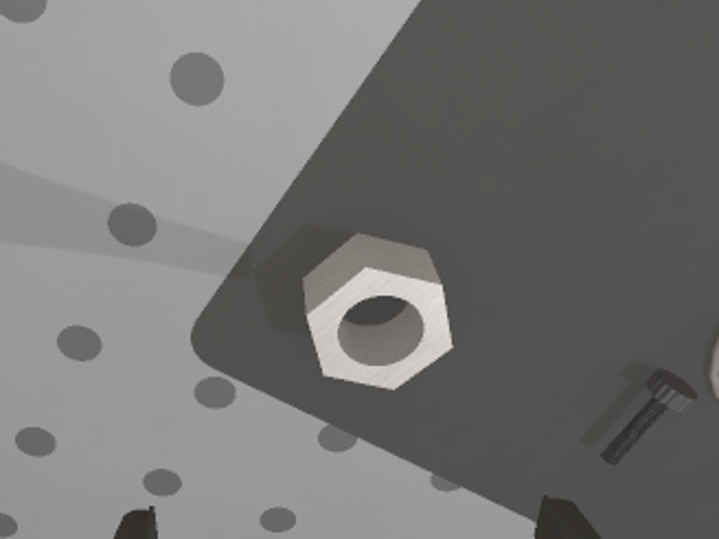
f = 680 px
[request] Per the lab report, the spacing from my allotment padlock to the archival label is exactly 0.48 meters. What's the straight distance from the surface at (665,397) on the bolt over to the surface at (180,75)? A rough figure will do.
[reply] 0.18 meters
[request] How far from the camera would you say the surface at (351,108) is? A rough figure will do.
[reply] 0.18 meters
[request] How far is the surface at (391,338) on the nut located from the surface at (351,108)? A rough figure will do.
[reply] 0.07 meters
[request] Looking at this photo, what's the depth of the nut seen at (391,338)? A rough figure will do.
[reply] 0.21 meters
